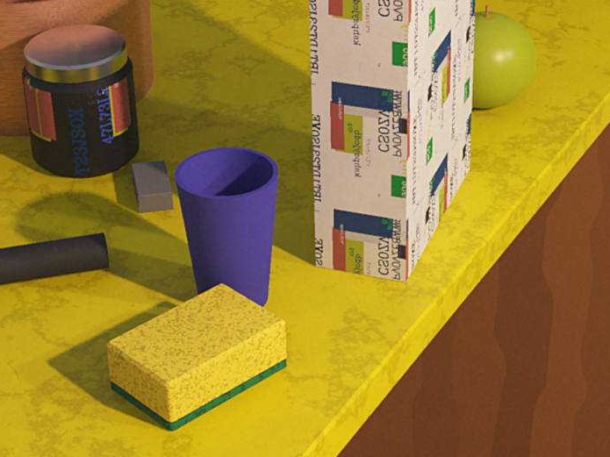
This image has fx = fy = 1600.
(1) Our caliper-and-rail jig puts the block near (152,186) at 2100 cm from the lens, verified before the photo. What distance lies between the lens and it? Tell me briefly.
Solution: About 117.8 cm, going by the photo. Is 2100 cm a typo?
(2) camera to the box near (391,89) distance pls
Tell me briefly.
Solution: Its depth is about 101.5 cm.
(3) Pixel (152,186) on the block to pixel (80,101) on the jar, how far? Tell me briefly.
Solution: Looks like 8.2 cm.
